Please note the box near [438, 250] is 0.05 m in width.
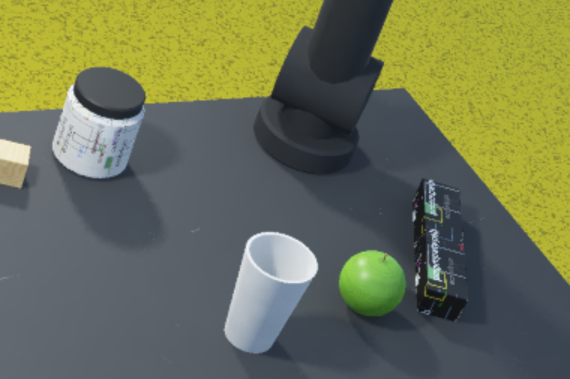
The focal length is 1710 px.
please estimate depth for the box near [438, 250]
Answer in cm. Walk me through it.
Actual span = 5.0 cm (from the question)
Edge pixels: (414, 251), (462, 249)
Span in pixels = √((462 - 414)² + (251 - 249)²) = 48 px
Depth = focal length × actual span / span in pixels = 1710 × 5.0 / 48 = 178.1 cm
